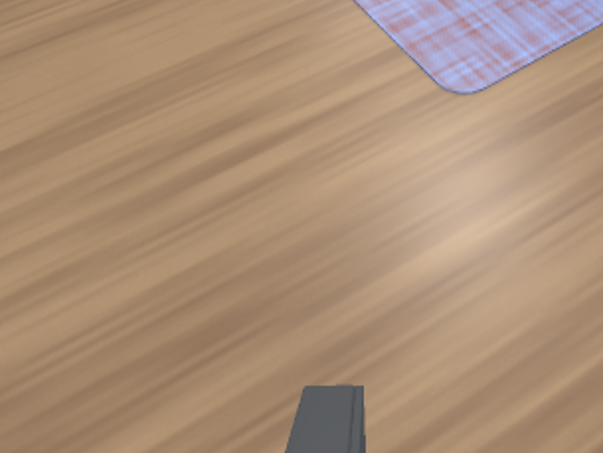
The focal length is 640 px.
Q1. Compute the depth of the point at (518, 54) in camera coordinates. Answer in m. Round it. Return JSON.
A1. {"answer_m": 0.19}

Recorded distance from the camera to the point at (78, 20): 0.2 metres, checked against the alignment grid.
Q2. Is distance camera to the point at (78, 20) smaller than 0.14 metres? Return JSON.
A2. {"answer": false}

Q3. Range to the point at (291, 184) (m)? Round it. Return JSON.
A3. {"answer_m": 0.16}

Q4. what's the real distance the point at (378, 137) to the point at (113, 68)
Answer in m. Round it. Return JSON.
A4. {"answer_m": 0.08}

